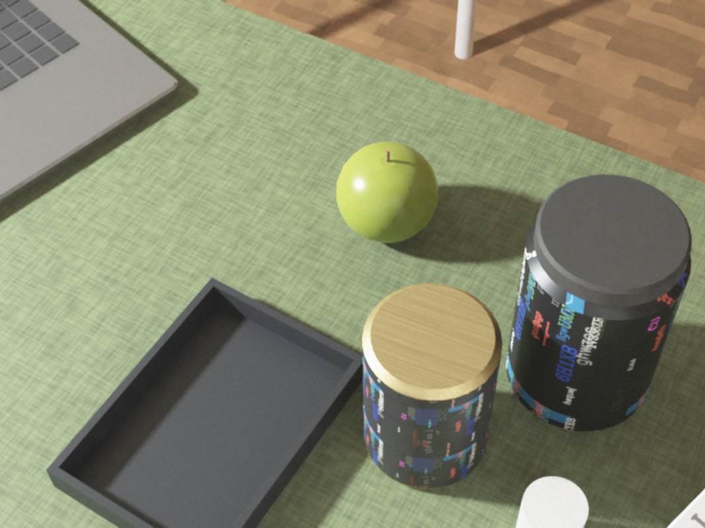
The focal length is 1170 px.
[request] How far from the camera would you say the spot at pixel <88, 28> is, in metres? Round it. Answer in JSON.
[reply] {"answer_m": 0.91}
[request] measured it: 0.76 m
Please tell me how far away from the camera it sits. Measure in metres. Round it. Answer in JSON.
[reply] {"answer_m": 0.76}
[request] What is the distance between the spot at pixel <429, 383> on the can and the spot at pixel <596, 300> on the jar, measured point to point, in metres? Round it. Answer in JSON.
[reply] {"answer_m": 0.08}
